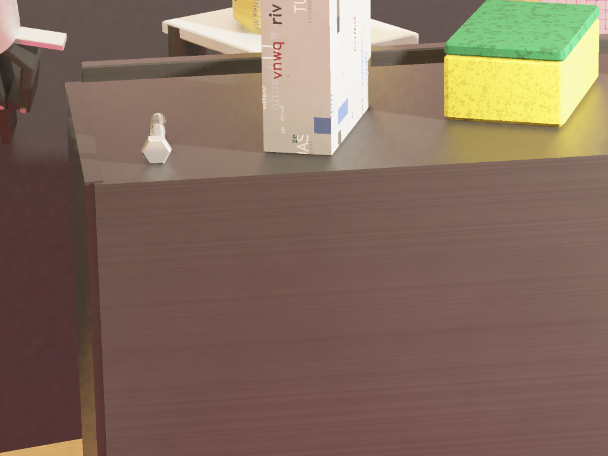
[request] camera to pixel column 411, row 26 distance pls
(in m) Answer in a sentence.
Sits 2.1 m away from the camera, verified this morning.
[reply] The distance from the camera to pixel column 411, row 26 is 2.1 m.
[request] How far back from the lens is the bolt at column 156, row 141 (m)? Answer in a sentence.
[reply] The depth of the bolt at column 156, row 141 is 1.27 m.
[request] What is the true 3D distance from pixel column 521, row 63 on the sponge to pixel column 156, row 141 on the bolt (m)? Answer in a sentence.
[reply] Going straight from pixel column 521, row 63 on the sponge to pixel column 156, row 141 on the bolt covers 0.19 m.
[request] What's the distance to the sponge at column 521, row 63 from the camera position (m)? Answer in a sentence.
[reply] The camera sees the sponge at column 521, row 63 at a depth of 1.31 m.
